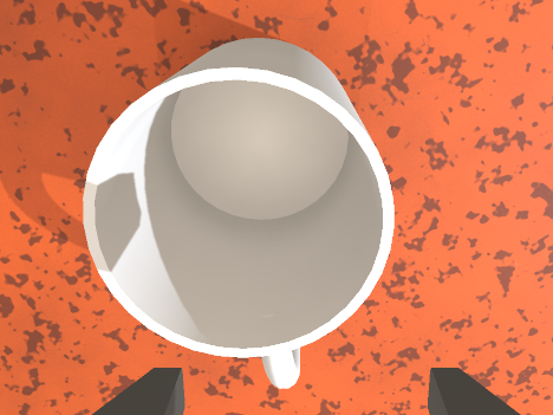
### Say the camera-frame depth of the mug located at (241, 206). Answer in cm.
~26.5 centimeters

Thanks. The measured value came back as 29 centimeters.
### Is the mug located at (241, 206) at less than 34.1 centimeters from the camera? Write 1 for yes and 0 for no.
1

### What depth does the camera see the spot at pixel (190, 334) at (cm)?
~18.8 centimeters

